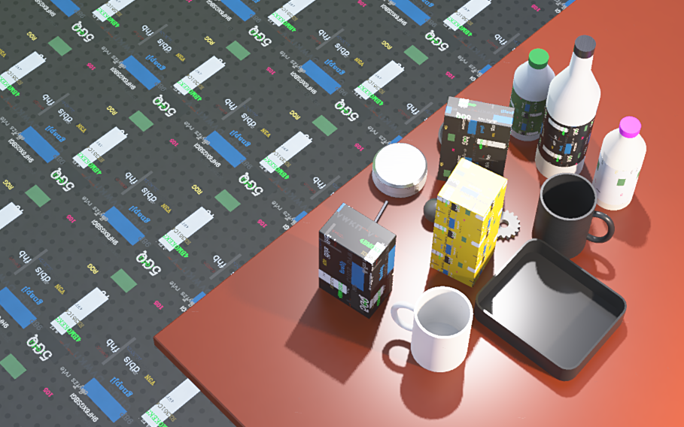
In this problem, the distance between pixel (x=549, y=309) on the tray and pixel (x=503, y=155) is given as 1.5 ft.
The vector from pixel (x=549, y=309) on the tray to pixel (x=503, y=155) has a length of 1.5 ft.
